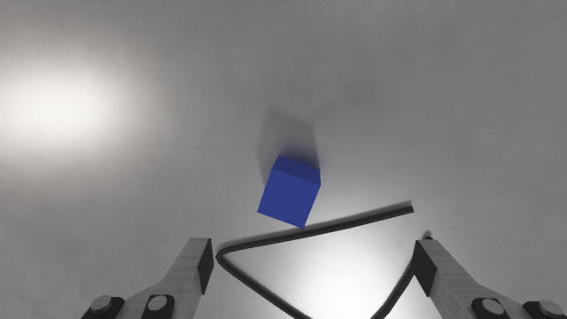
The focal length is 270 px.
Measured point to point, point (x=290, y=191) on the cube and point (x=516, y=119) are 16.4 cm apart.
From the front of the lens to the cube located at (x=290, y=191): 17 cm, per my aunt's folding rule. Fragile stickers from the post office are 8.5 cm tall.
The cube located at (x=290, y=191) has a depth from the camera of 17 cm.
